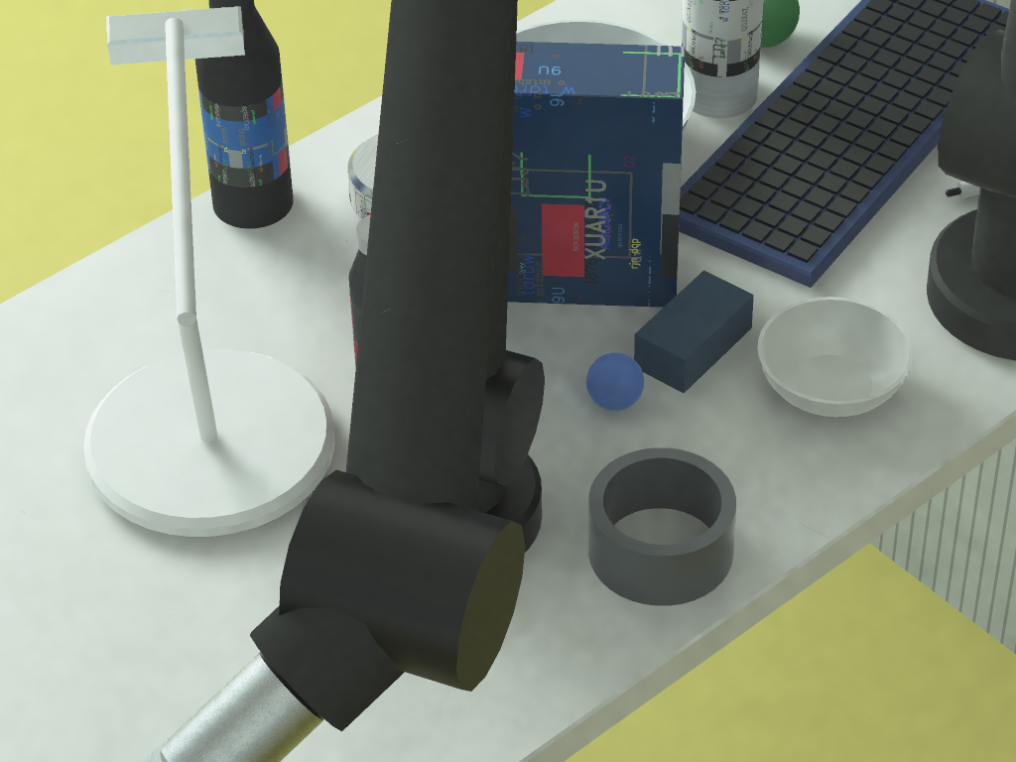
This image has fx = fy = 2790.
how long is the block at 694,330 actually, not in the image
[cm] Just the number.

9

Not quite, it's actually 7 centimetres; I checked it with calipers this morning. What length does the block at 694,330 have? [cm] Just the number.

7

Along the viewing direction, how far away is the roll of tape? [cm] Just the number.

143

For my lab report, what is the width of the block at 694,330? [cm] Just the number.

4

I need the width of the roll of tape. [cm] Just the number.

7

